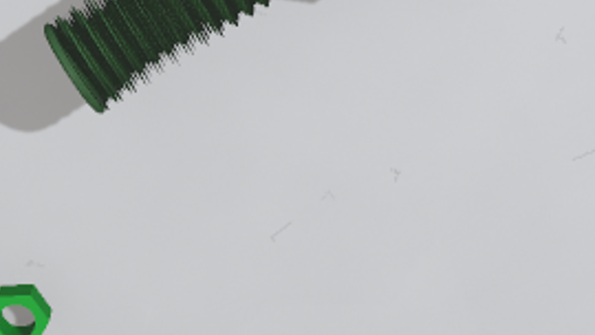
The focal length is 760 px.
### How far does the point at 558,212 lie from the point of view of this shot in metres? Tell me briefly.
The camera is 0.188 m from the point at 558,212.

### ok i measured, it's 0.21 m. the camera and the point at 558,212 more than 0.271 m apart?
No

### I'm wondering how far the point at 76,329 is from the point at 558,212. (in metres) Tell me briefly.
0.126 m

